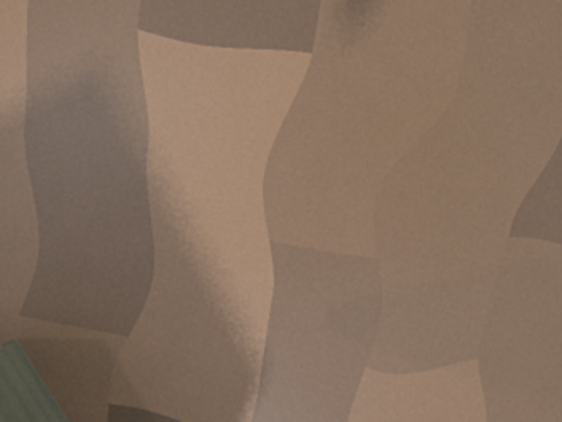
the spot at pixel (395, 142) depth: 15.6 cm.
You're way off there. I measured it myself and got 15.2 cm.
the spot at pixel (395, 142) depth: 15.2 cm.
